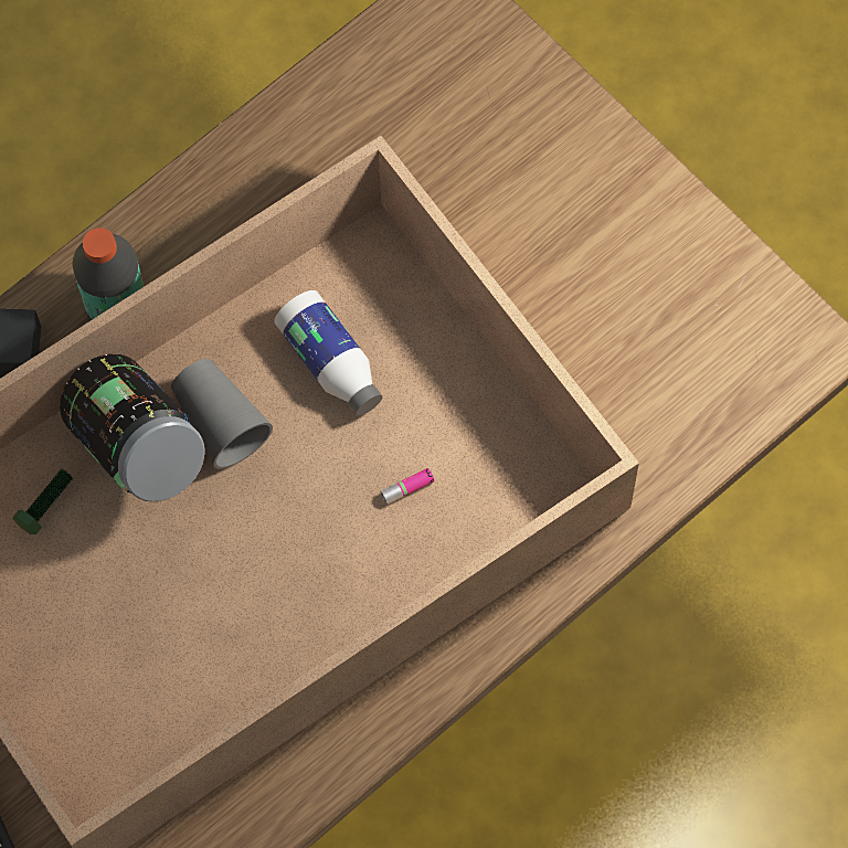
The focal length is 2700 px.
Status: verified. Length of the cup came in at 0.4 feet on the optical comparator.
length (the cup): 0.4 feet.
